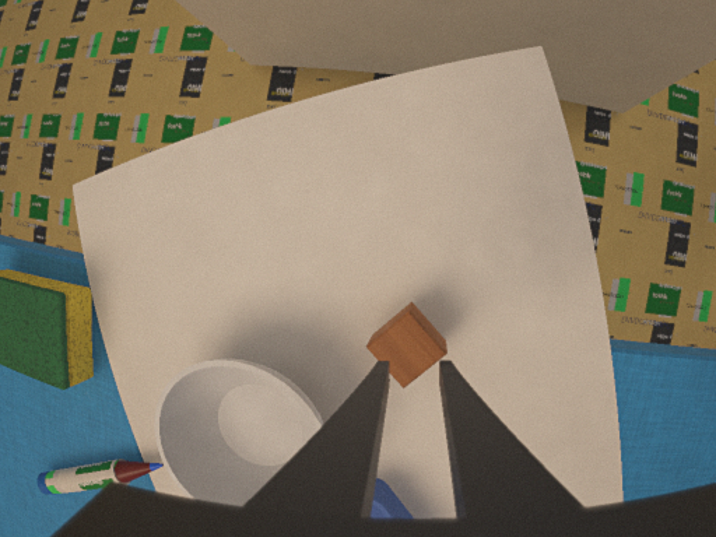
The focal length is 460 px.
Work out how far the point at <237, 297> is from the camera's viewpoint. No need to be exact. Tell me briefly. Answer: Its depth is about 10 inches.
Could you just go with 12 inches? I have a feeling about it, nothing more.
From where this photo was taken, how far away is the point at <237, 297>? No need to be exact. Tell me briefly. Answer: Looks like 10 inches.
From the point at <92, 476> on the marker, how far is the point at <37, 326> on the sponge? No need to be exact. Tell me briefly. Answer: Approximately 4 inches.
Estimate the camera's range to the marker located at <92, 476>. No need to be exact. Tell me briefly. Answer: Roughly 10 inches from the viewpoint.
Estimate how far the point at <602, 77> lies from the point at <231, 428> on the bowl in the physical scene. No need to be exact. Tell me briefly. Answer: Approximately 31 inches.
